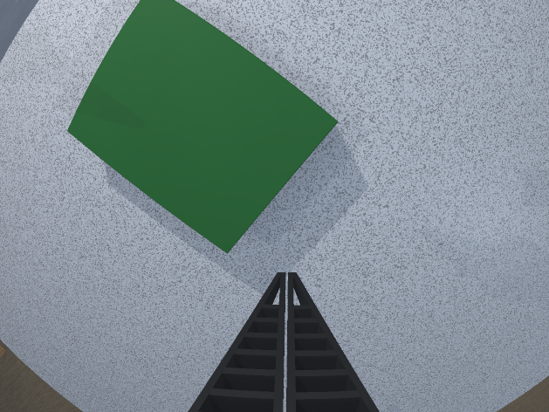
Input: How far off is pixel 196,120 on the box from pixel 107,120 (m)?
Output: 0.079
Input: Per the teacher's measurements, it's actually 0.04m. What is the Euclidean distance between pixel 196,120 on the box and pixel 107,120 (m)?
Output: 0.04
